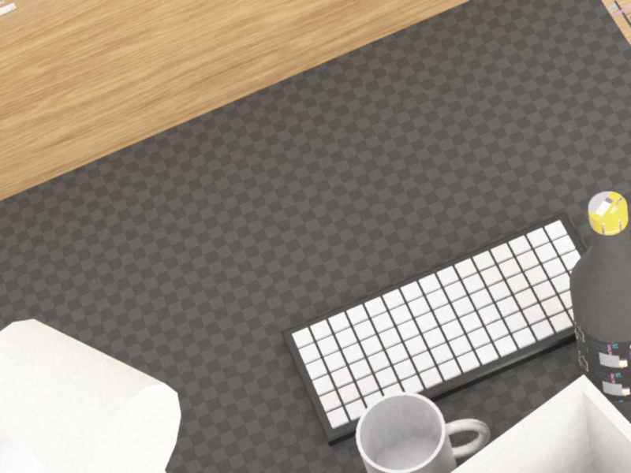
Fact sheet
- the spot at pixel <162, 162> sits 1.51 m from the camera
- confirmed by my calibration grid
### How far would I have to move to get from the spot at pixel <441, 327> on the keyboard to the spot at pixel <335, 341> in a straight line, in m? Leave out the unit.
0.08

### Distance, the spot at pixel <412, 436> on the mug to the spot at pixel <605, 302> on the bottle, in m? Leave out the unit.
0.22

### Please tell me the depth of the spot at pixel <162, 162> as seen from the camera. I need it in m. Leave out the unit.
1.51

